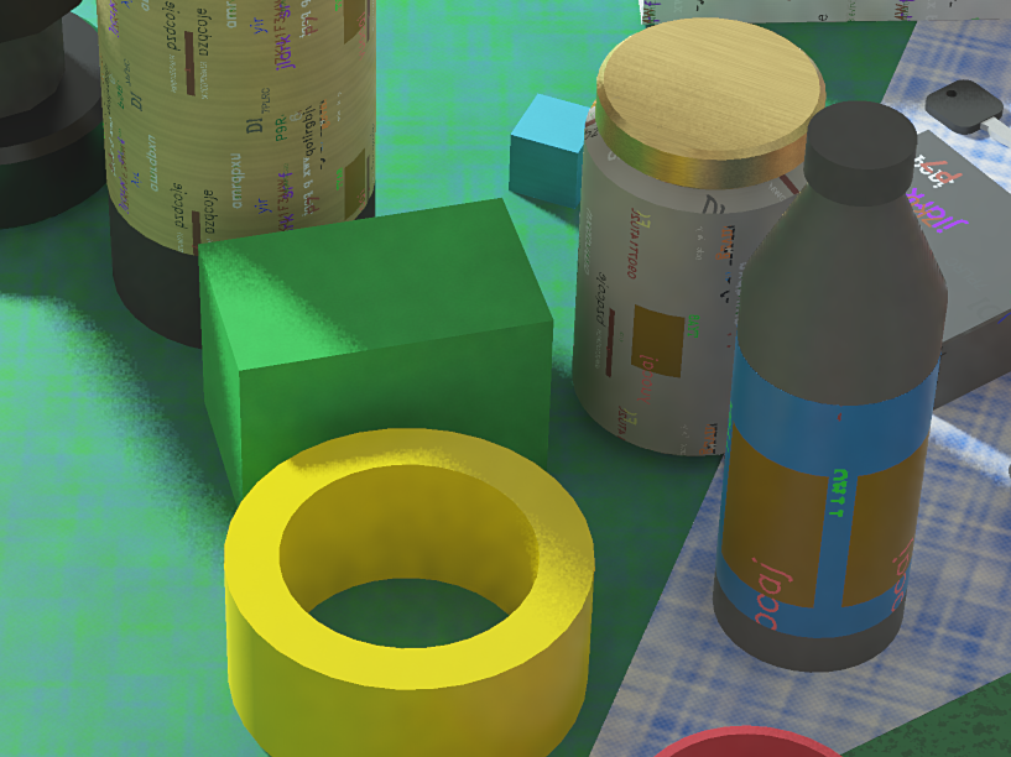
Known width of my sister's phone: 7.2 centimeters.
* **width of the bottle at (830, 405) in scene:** 5.7 centimeters
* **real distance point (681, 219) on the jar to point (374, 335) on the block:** 9.9 centimeters
